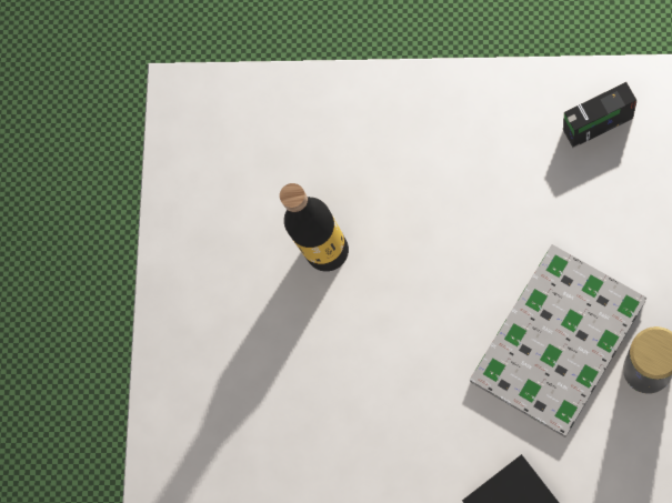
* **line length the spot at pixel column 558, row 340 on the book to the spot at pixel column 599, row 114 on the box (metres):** 0.31
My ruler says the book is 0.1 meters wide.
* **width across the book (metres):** 0.1
